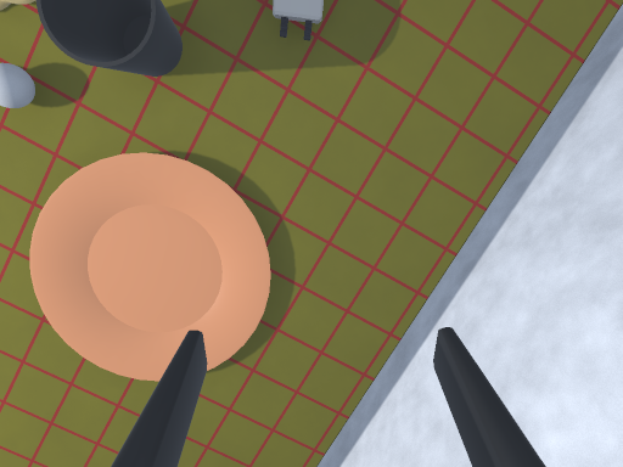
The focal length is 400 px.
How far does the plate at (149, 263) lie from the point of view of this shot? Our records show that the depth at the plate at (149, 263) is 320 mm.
320 mm.
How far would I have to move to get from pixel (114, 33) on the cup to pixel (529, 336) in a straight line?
About 340 mm.
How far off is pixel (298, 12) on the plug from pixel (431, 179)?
About 156 mm.
